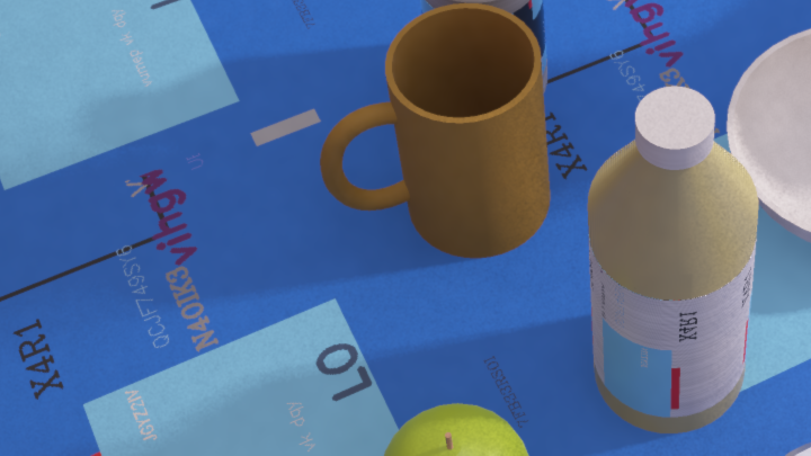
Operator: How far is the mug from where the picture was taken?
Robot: Around 808 mm
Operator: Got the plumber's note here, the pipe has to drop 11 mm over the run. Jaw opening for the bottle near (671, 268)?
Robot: Around 66 mm
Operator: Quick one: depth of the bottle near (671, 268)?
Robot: Around 711 mm
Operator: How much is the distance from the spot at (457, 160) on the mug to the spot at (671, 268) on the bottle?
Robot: Around 140 mm
